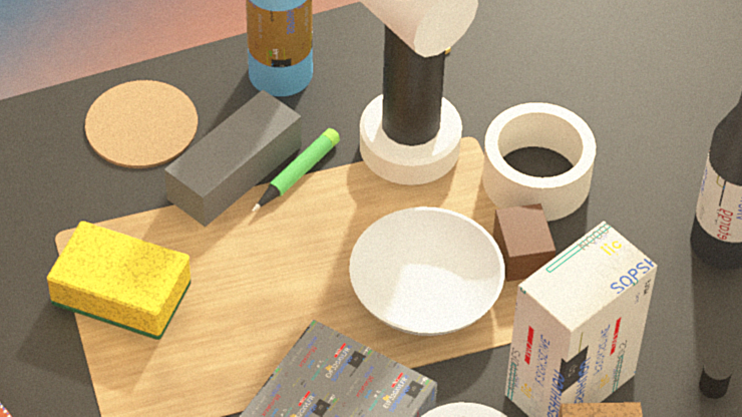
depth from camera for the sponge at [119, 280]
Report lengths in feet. about 5.5 feet
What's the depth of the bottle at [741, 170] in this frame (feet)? about 5.4 feet
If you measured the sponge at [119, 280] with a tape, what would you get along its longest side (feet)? about 0.4 feet
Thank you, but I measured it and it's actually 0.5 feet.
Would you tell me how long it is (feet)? 0.5 feet
